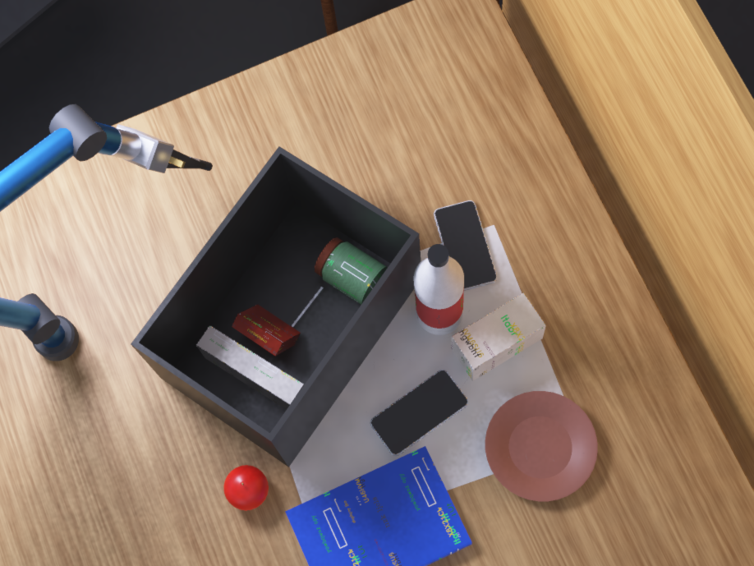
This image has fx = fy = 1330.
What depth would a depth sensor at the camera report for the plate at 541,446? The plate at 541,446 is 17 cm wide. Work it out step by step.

Real size = 17.0 cm (as stated)
Endpoints: (485, 446), (597, 446)
Size in pixels = 597 - 485 = 112 px
Distance from the camera = focal length × real size / size in pixels = 1330 × 17.0 / 112 = 201.9 cm
